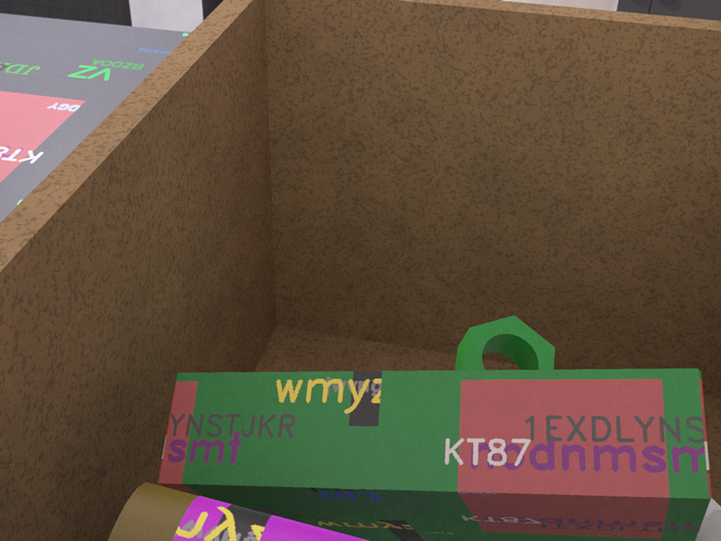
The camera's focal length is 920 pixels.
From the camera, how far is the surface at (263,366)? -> 55 cm
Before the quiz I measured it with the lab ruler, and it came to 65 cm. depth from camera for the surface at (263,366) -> 65 cm
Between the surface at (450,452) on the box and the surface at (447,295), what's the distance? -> 32 cm
